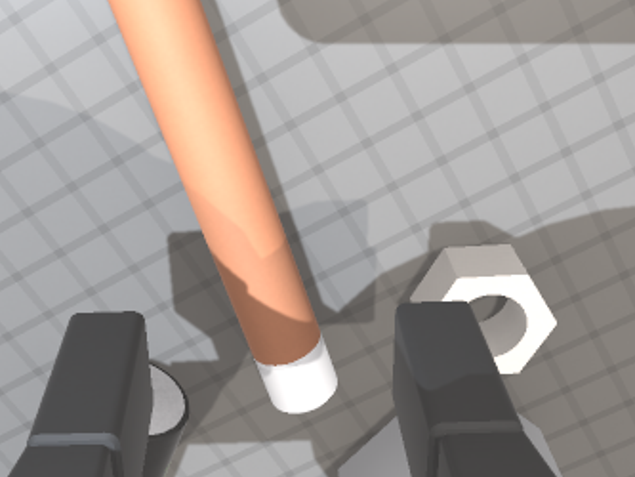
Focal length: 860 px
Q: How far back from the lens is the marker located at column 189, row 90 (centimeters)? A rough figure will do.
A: ~12 cm.
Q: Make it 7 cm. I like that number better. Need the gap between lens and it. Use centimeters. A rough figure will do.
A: ~12 cm.
